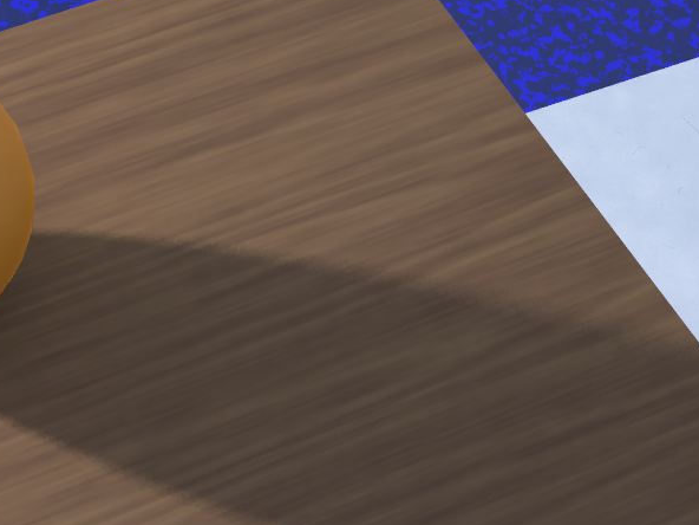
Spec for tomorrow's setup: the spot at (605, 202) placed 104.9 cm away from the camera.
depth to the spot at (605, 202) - 129.6 cm.
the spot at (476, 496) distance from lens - 57.8 cm.
